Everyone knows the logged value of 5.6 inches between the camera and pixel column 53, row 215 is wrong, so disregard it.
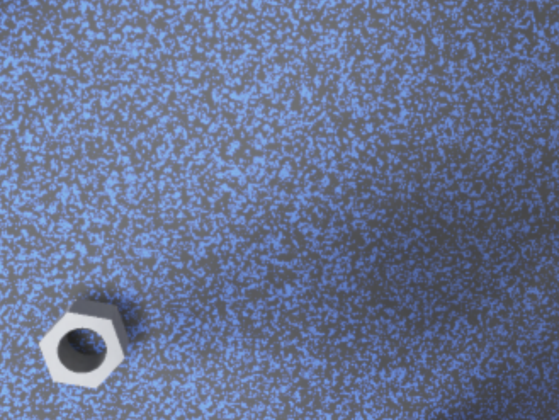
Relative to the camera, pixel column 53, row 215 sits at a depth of 5.4 inches.
